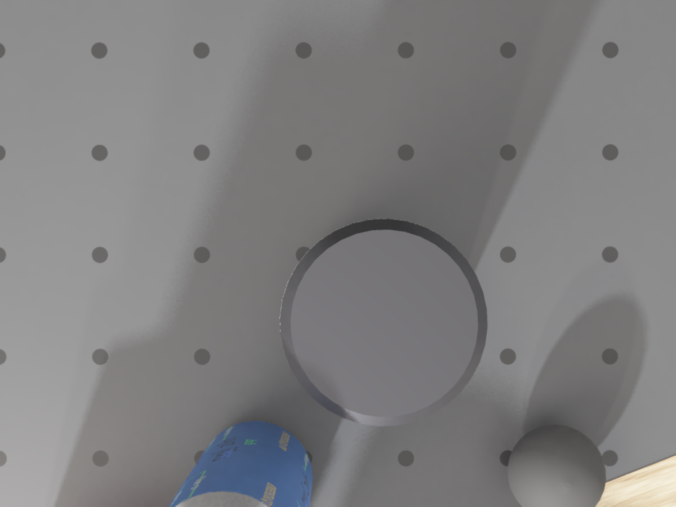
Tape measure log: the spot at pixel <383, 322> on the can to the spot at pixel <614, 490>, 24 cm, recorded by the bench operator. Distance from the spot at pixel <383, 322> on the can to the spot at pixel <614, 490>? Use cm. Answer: 24 cm
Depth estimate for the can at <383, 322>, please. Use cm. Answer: 43.7 cm
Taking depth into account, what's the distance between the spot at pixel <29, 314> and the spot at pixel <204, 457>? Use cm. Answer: 15.8 cm
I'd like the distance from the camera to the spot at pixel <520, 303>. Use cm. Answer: 58.3 cm
